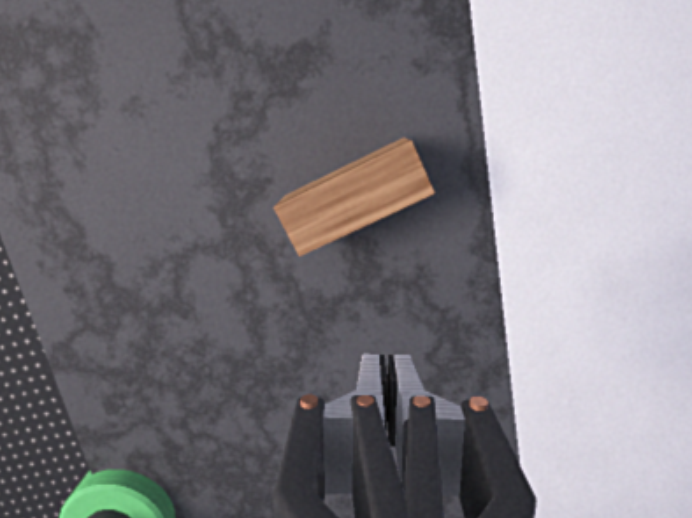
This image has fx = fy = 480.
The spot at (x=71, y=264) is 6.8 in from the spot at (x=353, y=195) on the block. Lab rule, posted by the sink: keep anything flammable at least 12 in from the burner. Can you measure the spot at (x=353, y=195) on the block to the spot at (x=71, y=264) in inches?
It's 6.8 in.
